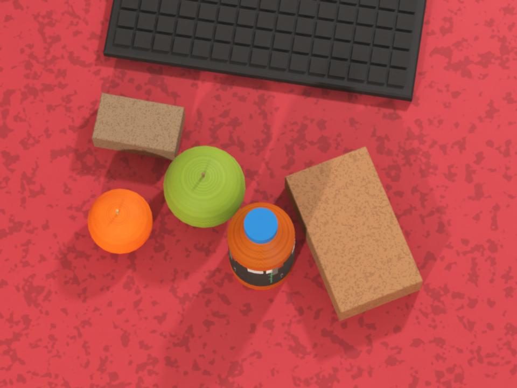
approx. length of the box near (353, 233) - 0.5 ft
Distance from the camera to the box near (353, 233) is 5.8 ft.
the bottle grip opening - 0.2 ft
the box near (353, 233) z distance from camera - 5.8 ft
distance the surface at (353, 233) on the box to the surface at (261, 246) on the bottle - 0.3 ft
